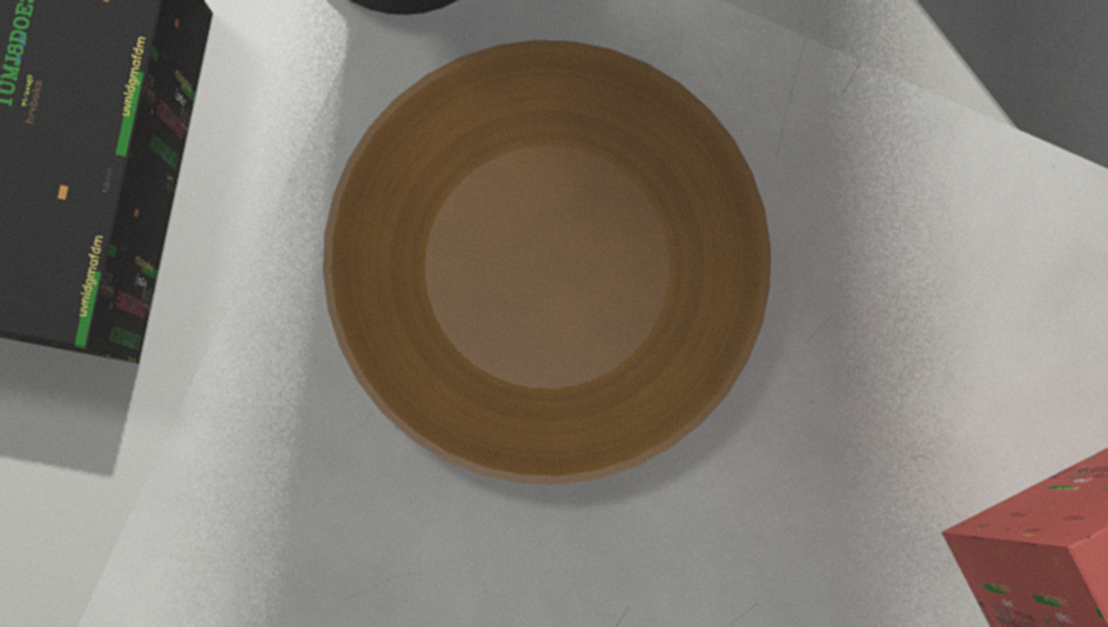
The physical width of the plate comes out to 15.7 centimeters.
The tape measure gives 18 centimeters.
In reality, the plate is 18 centimeters wide.
